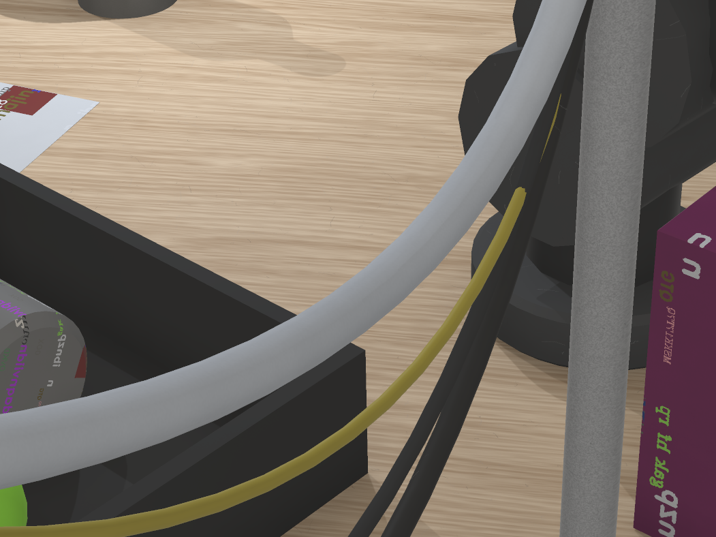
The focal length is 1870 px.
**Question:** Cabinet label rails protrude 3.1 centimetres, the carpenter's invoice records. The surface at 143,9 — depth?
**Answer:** approximately 136.6 centimetres

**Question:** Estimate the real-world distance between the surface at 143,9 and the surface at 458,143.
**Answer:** approximately 29.6 centimetres

